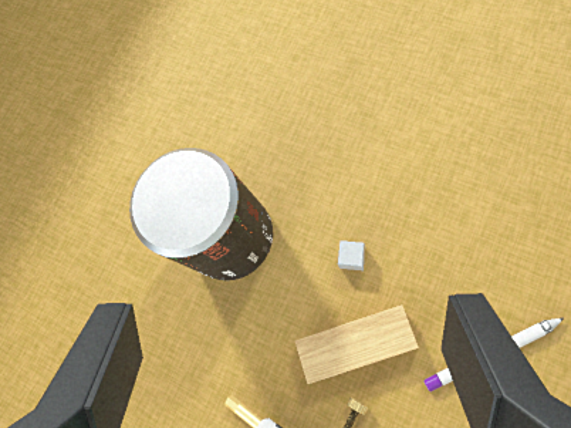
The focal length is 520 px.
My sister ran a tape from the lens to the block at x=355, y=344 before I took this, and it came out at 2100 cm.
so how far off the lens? Roughly 37.6 cm. The 2100 cm figure must have the wrong number or unit.
